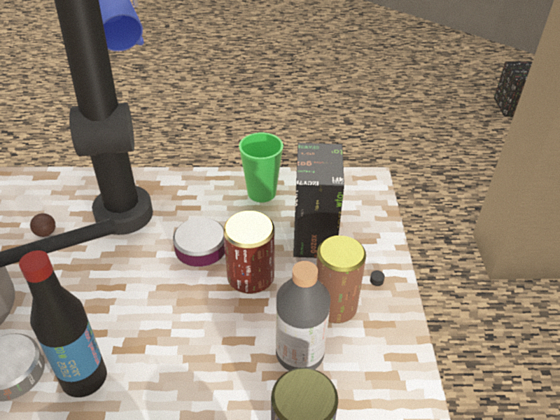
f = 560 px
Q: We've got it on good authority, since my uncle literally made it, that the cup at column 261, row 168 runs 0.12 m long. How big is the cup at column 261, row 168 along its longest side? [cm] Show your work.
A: True span ≈ 12.0 cm (as stated)
So the length is 12.0 cm.
